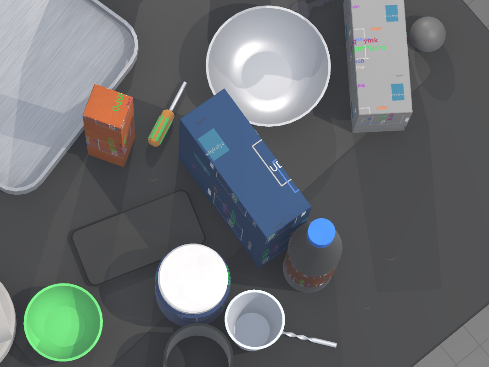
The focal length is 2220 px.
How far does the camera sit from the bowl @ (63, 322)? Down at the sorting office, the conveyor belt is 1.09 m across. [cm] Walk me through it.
Actual size ≈ 9.2 cm
Edge pixels: (24, 322), (102, 322)
Apparent size = 102 - 24 = 78 px
Depth = focal length · actual size / apparent size = 2220 · 9.2 / 78 = 261.8 cm
